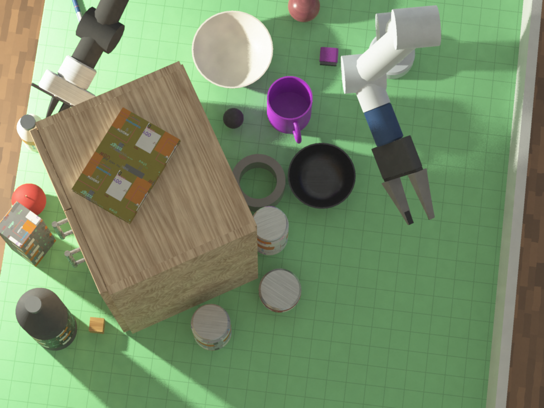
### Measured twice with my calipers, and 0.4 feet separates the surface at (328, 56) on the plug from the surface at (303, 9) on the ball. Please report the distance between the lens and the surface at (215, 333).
around 10.9 feet

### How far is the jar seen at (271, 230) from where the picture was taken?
around 11 feet

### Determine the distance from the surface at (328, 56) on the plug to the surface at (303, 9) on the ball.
0.4 feet

